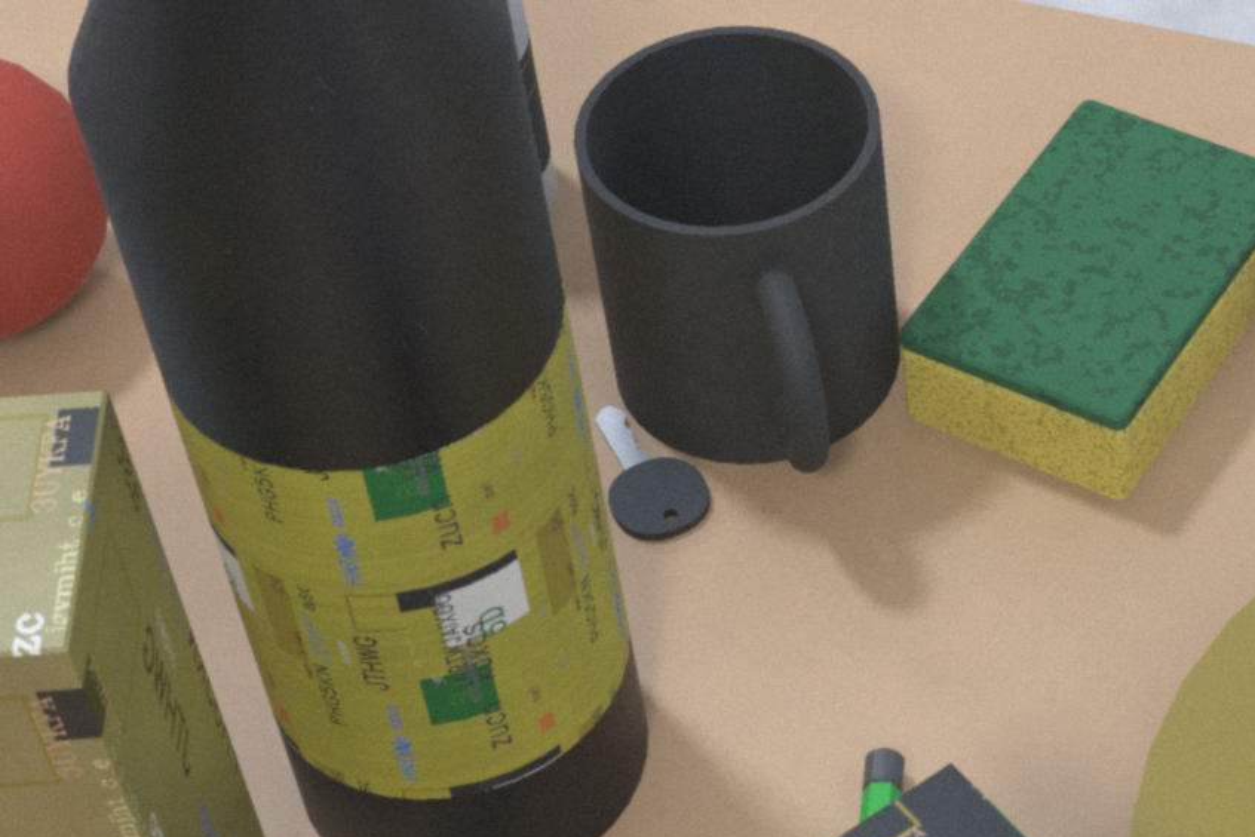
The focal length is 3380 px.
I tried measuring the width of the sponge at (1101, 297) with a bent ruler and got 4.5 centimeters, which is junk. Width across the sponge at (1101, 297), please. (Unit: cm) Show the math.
Depth ~ 91.5 cm
Edge pixels: (991, 216), (1214, 374)
Size in pixels = sqrt((1214 - 991)**2 + (374 - 216)**2) = 273 px
Actual size = depth * size in pixels / focal length = 91.5 * 273 / 3380 = 7.4 cm
